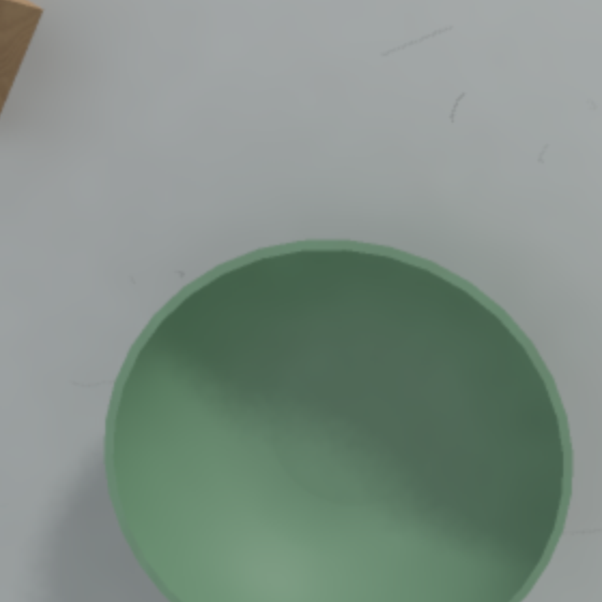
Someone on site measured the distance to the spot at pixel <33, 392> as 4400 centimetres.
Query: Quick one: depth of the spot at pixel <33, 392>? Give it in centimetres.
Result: I think there's been a mix-up: it looks like 32 centimetres, not 4400 centimetres.
